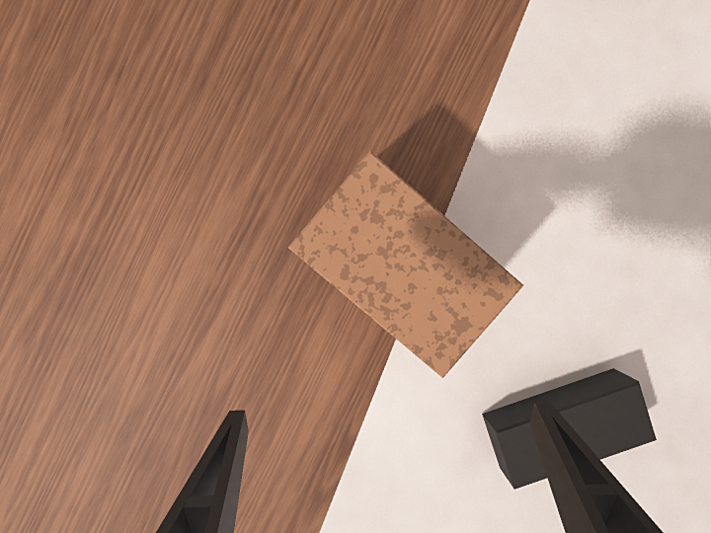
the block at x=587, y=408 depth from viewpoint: 27 cm
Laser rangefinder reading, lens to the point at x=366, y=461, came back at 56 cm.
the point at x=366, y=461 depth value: 56 cm
